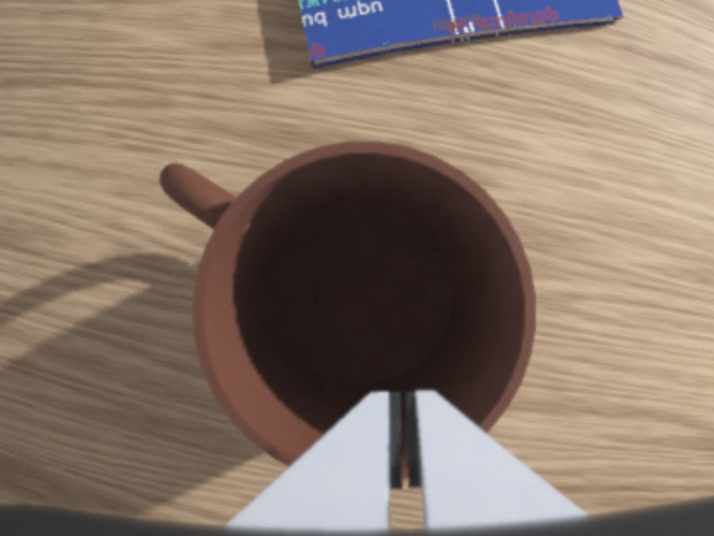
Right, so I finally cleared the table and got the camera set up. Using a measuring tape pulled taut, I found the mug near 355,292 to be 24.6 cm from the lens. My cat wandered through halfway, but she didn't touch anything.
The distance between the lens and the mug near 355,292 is 24.6 cm.
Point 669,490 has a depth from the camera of 25.1 cm.
